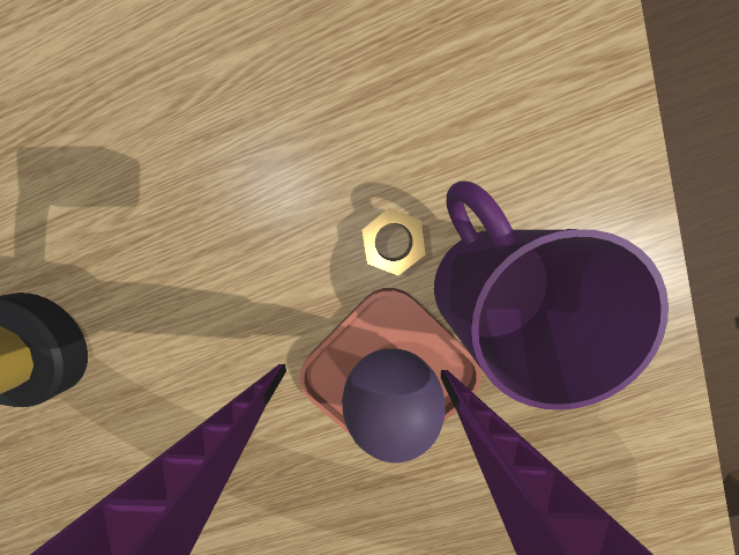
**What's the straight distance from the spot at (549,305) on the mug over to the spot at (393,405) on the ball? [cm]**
13 cm.

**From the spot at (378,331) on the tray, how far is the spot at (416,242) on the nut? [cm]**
7.5 cm.

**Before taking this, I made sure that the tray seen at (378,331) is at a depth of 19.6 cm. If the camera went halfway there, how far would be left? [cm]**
9.8 cm.

